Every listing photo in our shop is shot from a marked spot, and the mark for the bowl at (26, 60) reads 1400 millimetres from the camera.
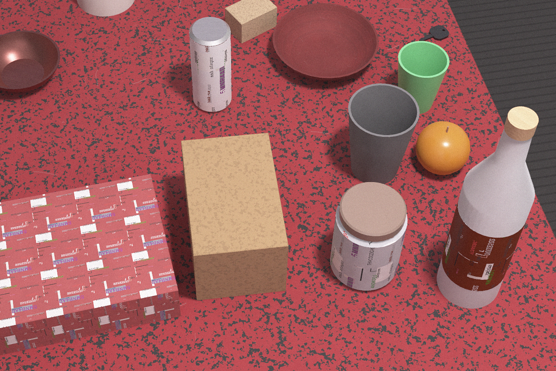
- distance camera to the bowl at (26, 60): 1400 millimetres
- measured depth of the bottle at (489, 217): 1034 millimetres
